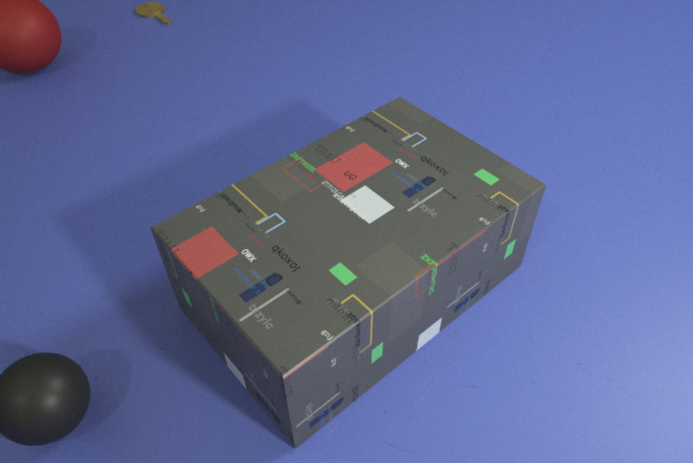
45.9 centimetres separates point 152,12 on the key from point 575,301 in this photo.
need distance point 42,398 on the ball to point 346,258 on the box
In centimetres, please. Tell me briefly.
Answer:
14 cm
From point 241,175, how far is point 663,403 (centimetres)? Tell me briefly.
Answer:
Straight line: 27.6 cm.
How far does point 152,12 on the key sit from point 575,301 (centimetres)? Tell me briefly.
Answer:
That's given as 45.9 cm.
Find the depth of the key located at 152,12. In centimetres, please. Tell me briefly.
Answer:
Depth: 55 cm.
